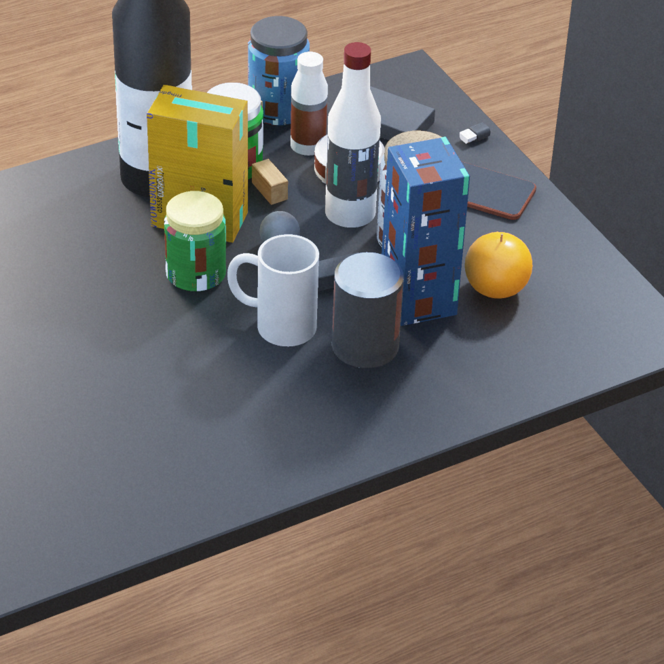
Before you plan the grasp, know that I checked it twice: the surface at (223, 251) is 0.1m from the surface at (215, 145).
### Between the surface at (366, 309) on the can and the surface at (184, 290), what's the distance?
0.21m.

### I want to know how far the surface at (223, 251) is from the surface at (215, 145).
0.1m.

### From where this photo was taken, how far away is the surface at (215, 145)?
1.93m.

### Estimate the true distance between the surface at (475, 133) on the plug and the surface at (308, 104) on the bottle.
0.19m.

